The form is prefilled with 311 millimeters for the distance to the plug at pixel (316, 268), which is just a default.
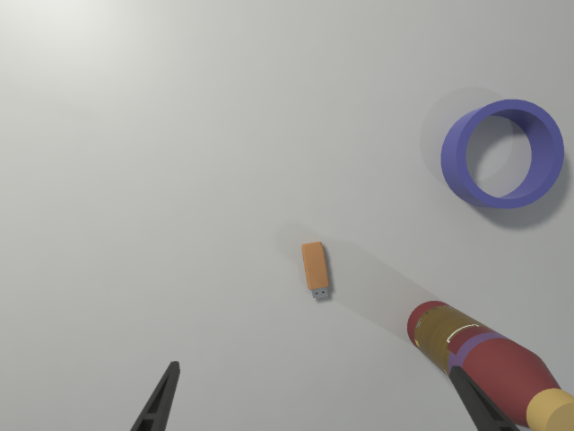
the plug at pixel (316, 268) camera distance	315 millimeters
